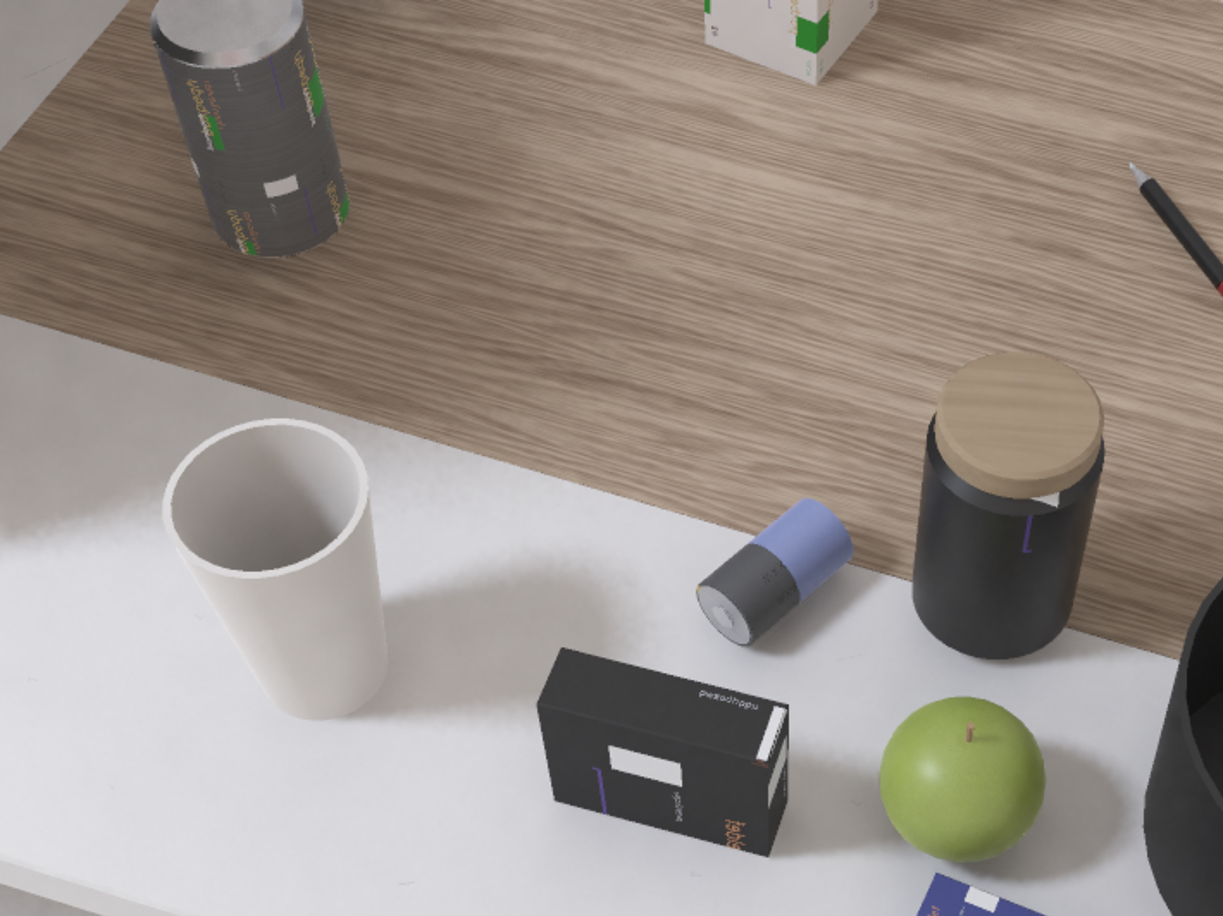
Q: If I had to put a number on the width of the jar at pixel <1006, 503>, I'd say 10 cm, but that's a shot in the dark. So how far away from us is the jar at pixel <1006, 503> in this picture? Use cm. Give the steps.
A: Physical size: about 6.4 cm
Opposite edges: (923, 491), (1091, 519)
Apparent size = sqrt((1091 - 923)^2 + (519 - 491)^2) = 170 px
Focal length: about 1970 px
Depth = focal length * physical size / apparent size = 1970 * 6.4 / 170 = 74.2 cm
